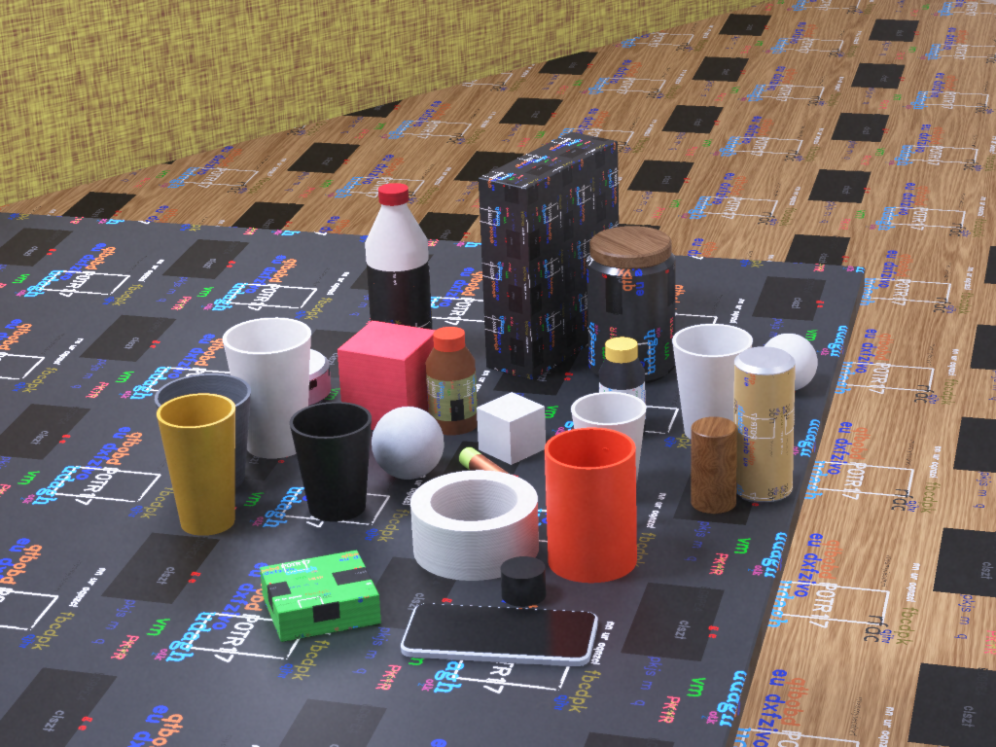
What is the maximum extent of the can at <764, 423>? 0.5ft or so.
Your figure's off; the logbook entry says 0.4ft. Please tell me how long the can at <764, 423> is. It's 0.4ft long.
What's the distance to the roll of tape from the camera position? Depth: 5.3ft.
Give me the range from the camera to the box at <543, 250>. Depth: 6.2ft.
